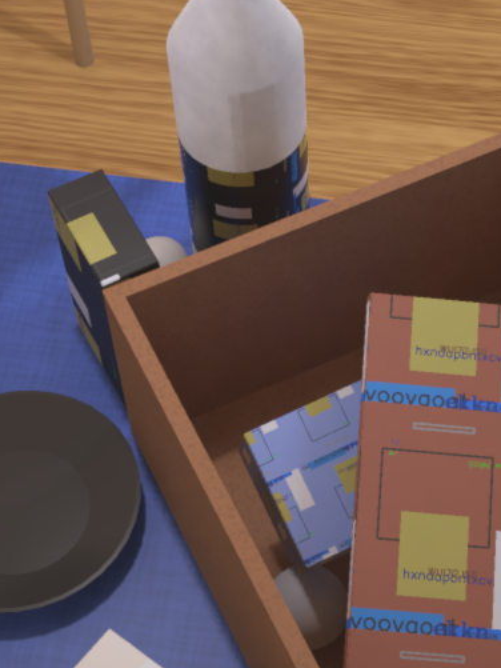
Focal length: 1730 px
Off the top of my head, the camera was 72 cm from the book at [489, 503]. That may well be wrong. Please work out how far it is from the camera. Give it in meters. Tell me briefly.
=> Close to 0.995 m.
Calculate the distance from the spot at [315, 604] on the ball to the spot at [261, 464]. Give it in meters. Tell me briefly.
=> About 0.103 m, straight-line.
